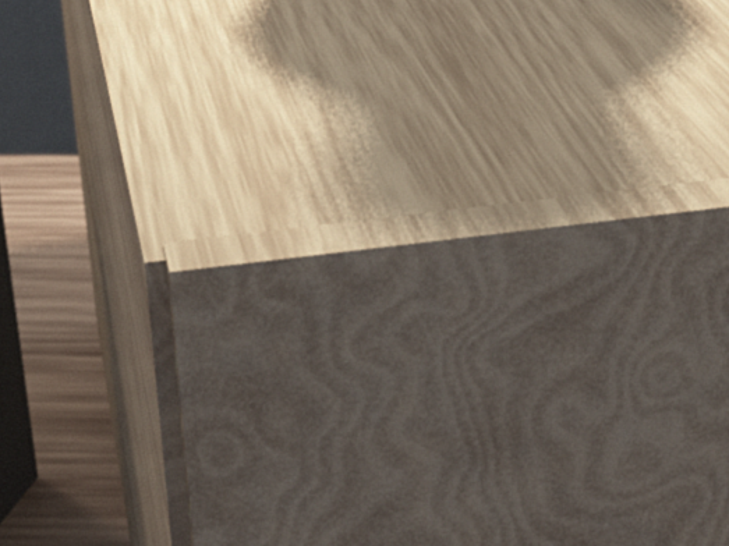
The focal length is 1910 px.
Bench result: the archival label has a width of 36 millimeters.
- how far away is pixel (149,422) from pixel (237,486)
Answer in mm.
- around 45 mm
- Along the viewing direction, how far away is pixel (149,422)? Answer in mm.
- around 364 mm
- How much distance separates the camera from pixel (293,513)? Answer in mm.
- around 328 mm
